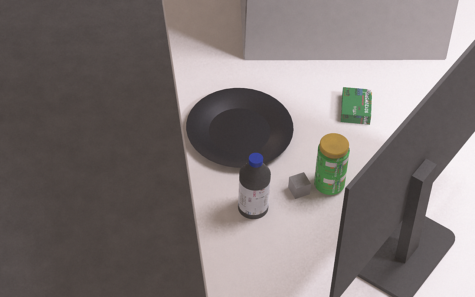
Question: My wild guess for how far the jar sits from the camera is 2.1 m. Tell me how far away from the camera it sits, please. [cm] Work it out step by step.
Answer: True size: about 6.8 cm
Opposite edges: (316, 162), (347, 165)
Apparent size = sqrt((347 - 316)^2 + (165 - 162)^2) = 31 px
Focal length: about 1250 px
Distance from the camera = focal length * true size / apparent size = 1250 * 6.8 / 31 = 274.2 cm
